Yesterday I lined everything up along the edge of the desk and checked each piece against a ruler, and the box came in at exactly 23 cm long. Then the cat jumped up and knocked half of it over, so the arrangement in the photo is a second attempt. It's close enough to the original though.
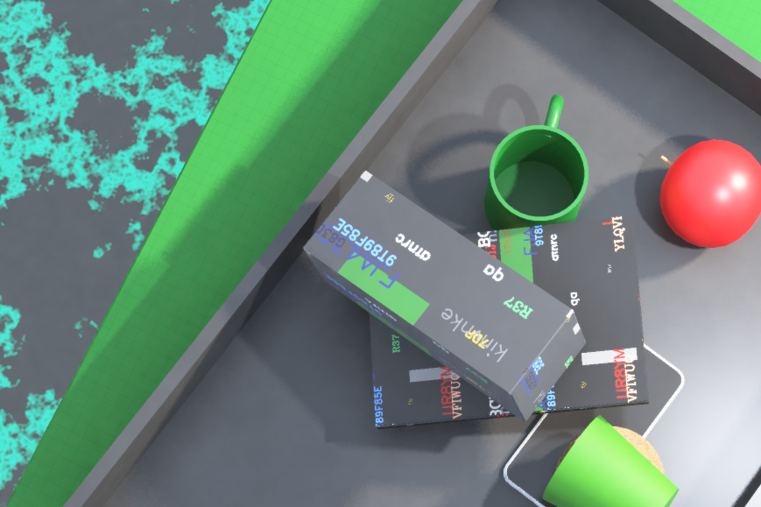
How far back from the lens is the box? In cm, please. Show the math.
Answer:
Real size = 23.0 cm (from the question)
Endpoints: (331, 212), (560, 374)
Apparent size = √((560 − 331)² + (374 − 212)²) = 281 px
Focal length ≈ 2190 px
Distance from the camera = focal length × real size ÷ apparent size = 2190 × 23.0 ÷ 281 = 179.3 cm
